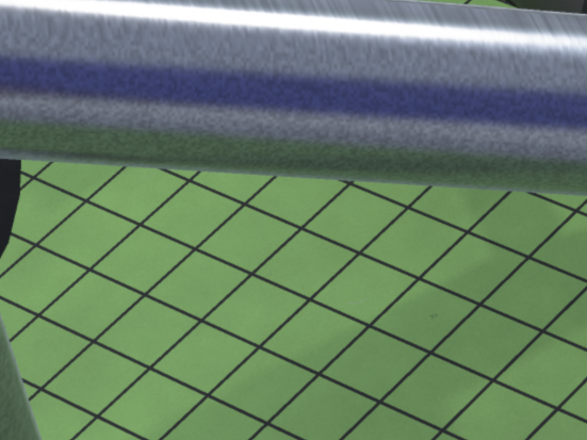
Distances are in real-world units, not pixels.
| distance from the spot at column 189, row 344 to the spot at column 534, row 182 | 9 in |
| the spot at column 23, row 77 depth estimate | 30 in |
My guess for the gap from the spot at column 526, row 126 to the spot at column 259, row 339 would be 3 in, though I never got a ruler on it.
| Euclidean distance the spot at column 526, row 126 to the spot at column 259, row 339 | 9 in |
